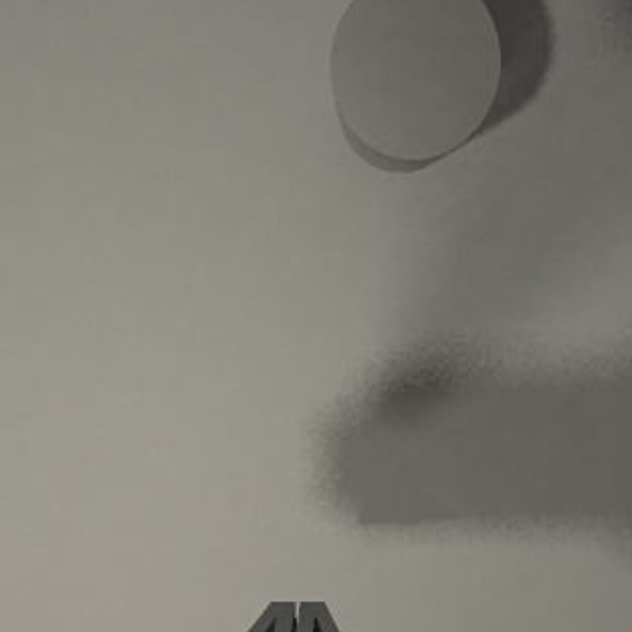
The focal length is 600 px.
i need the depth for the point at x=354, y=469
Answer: 13.3 cm
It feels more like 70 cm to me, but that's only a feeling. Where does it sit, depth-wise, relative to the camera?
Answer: 13.3 cm
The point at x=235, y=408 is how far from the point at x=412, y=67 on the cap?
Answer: 7.6 cm
